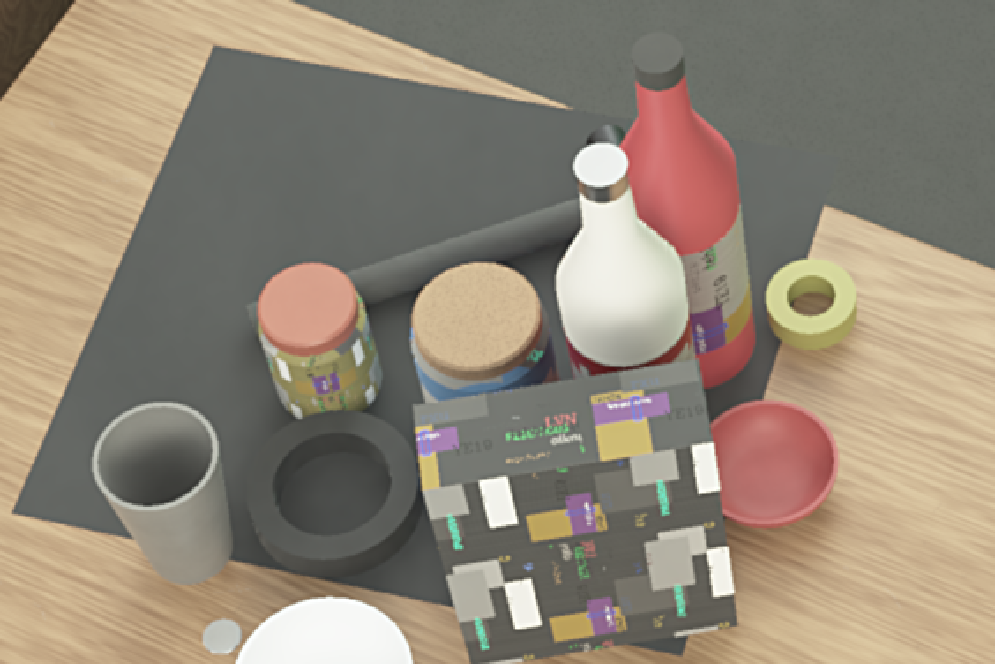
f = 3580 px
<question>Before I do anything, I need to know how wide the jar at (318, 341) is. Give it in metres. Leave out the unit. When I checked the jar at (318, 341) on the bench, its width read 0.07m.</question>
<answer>0.07</answer>
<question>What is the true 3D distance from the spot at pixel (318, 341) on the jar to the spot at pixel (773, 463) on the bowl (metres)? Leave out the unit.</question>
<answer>0.31</answer>
